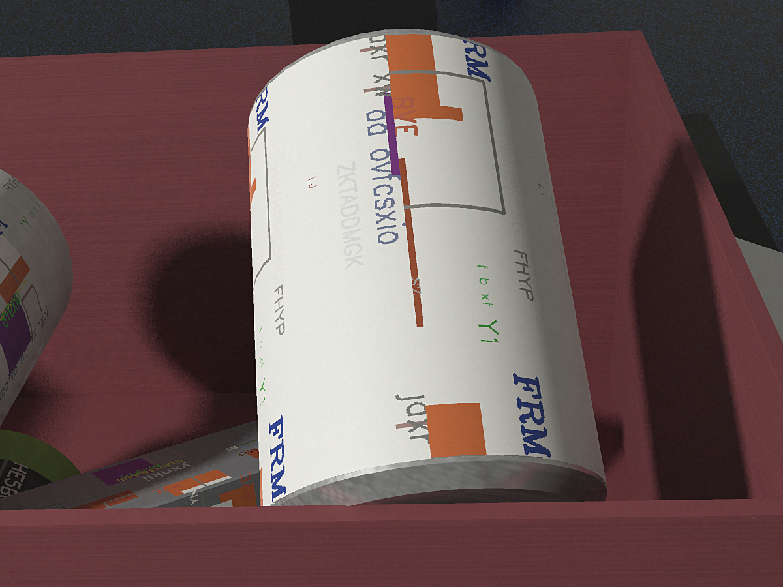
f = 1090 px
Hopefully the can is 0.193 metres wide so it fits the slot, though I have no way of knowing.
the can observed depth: 0.218 metres.
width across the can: 0.071 metres.
